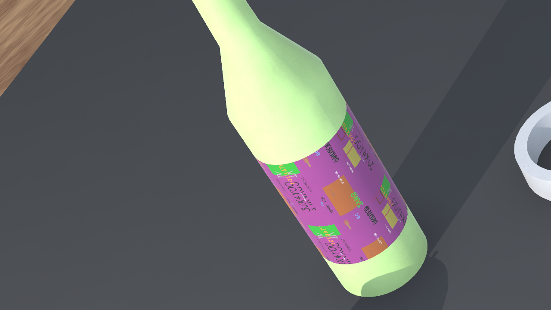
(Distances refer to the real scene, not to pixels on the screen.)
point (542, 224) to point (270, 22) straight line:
48.1 centimeters
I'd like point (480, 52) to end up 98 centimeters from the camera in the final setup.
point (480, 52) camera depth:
103.6 centimeters
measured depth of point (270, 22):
124.5 centimeters
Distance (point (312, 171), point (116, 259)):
33.5 centimeters
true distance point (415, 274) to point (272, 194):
19.5 centimeters
